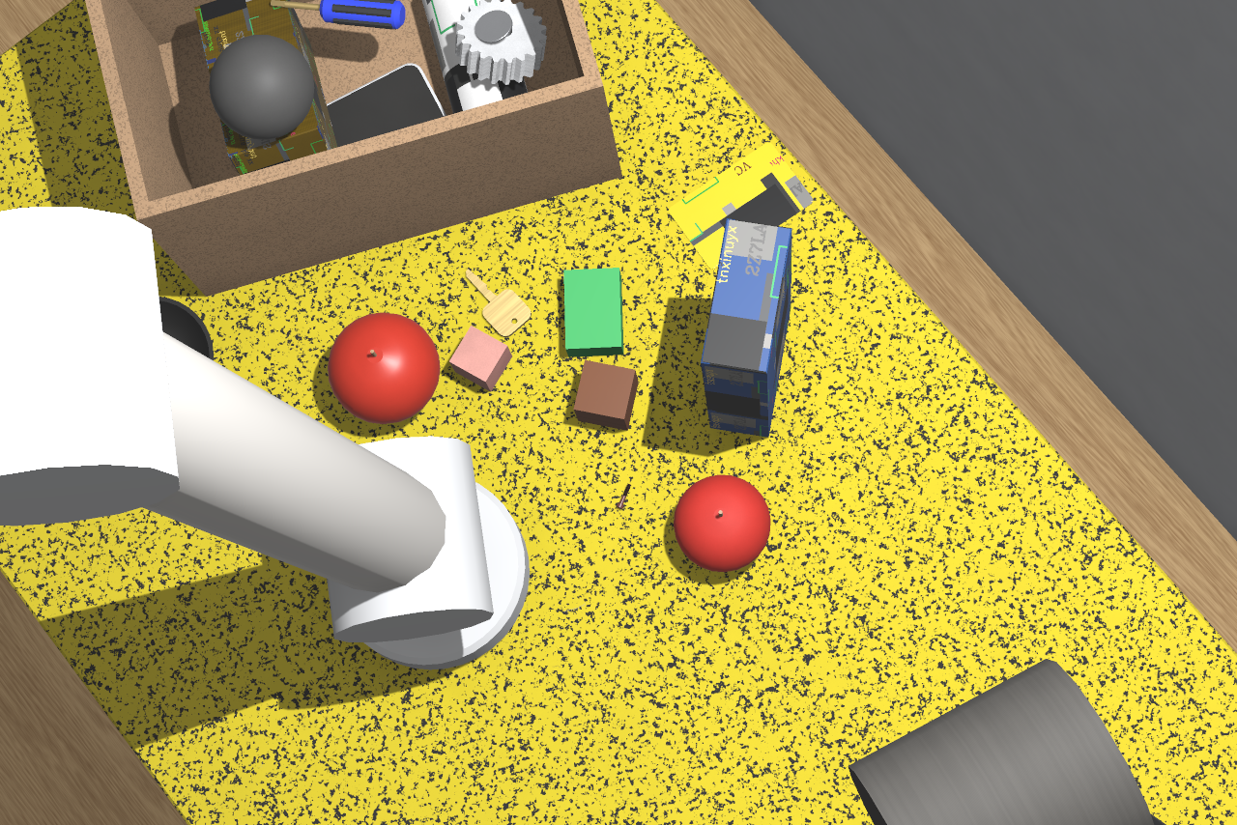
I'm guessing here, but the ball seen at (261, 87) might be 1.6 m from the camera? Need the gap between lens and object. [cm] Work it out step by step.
Actual span ≈ 6.5 cm
Endpoints: (209, 87), (313, 87)
Apparent span = 313 − 209 = 104 px
Focal length ≈ 2220 px
Depth = focal length × actual span / apparent span = 2220 × 6.5 / 104 = 138.8 cm
